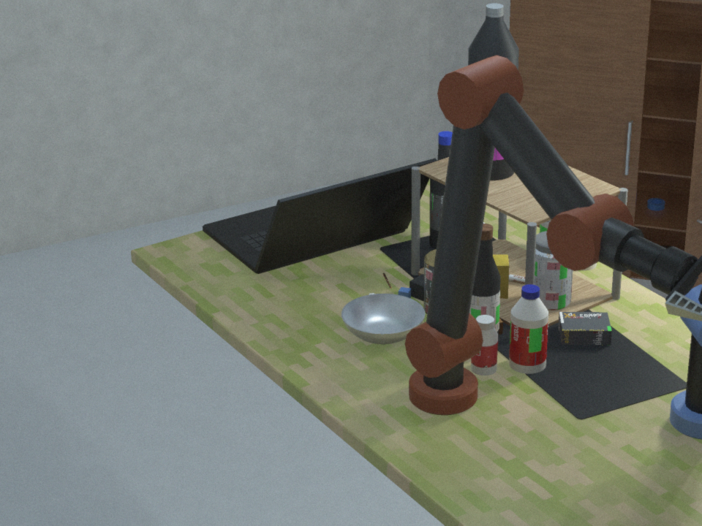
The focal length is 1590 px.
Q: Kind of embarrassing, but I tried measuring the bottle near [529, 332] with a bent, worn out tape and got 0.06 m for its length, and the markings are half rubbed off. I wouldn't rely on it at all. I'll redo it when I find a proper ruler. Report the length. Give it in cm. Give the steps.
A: Depth ~ 264.7 cm
Opposite edges: (527, 373), (530, 284)
Span in the image = sqrt((530 - 527)**2 + (373 - 284)**2) = 89 px
Real span = depth * span in the image / focal length = 264.7 * 89 / 1590 = 14.8 cm
